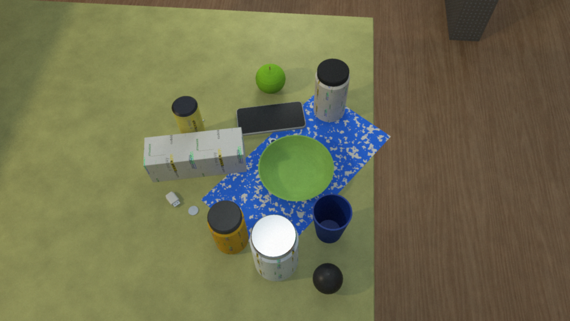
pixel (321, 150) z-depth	1002 mm
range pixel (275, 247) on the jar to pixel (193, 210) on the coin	259 mm
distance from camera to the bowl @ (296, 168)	1004 mm
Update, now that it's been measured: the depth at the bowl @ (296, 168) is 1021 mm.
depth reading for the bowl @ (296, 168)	1021 mm
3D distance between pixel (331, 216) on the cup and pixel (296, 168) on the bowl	142 mm
